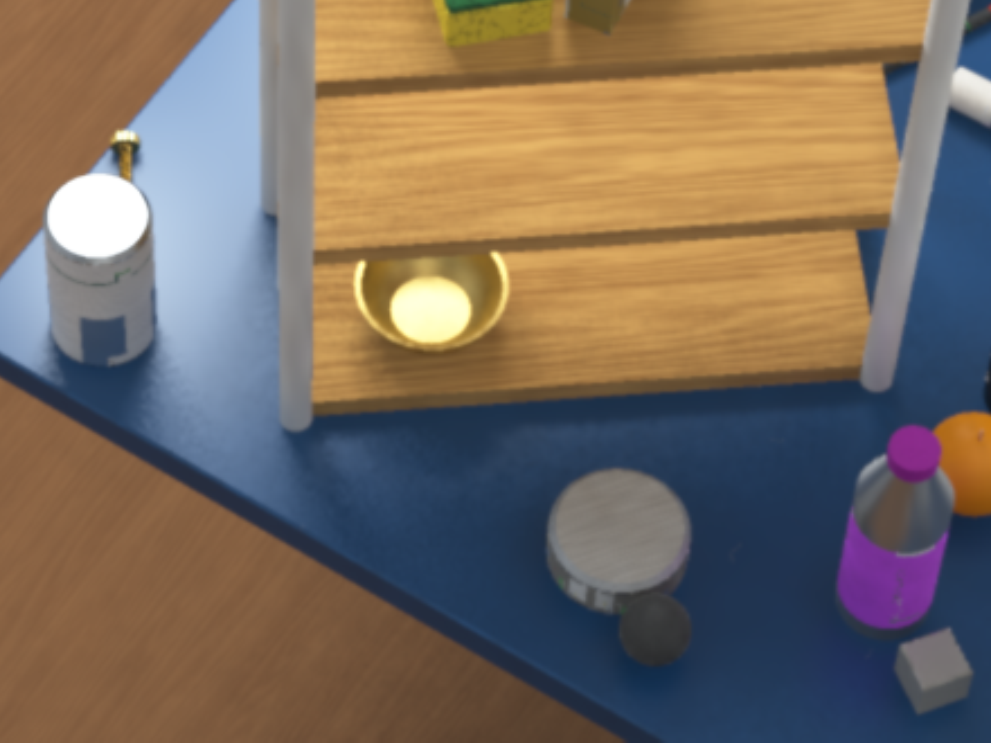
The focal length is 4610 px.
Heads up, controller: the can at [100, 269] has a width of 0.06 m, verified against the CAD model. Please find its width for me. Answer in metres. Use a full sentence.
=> For the can at [100, 269], the width is 0.06 m.
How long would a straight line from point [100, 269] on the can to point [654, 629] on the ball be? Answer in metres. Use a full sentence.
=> As the crow flies, point [100, 269] on the can to point [654, 629] on the ball is 0.37 m.
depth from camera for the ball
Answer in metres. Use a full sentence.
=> The camera is separated from the ball by 2.55 m.
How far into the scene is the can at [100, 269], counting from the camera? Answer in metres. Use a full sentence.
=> Along the camera's viewing axis, the can at [100, 269] is 2.6 m out.
